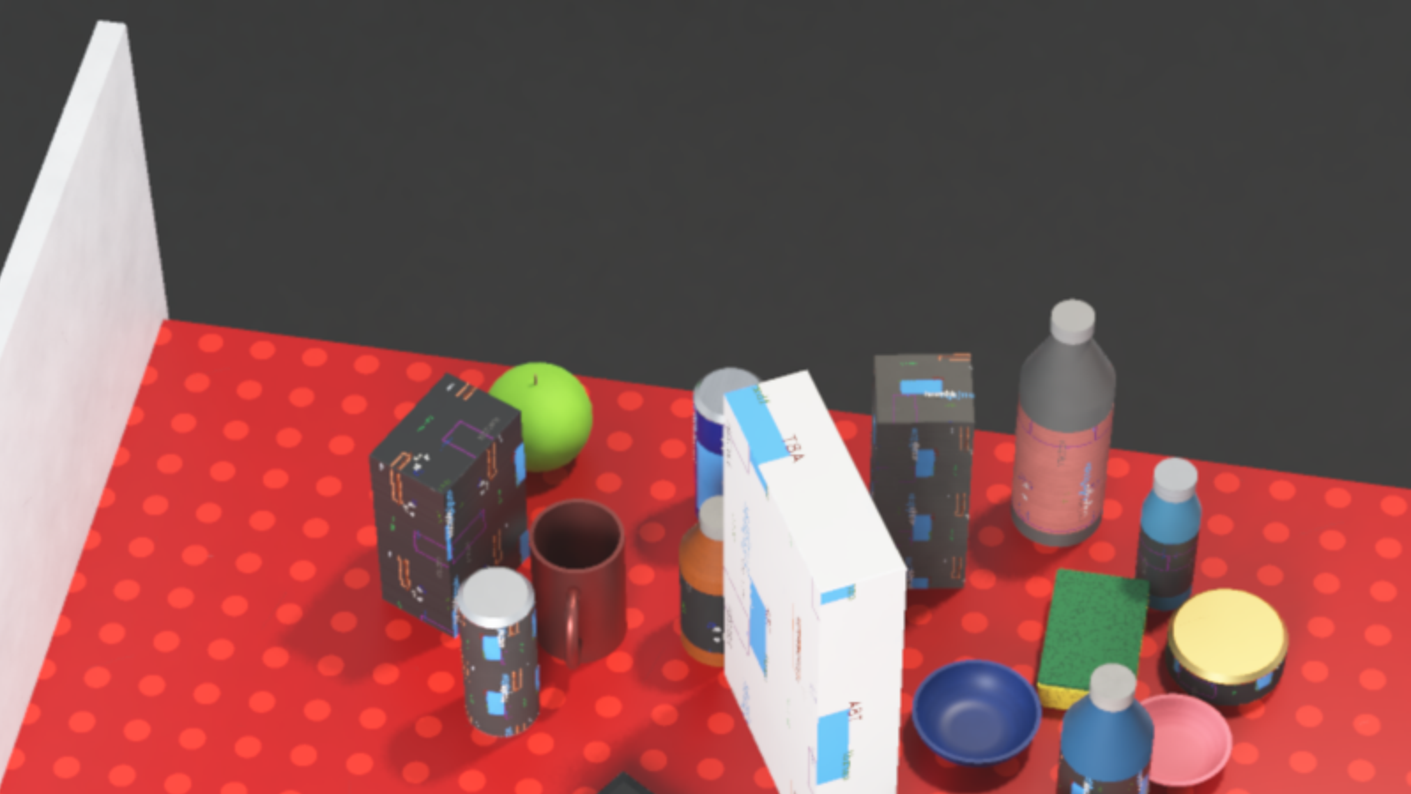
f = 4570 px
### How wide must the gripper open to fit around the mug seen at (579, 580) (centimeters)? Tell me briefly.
Looks like 6 centimetres.

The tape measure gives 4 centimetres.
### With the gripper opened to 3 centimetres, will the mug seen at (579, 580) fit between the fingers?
no

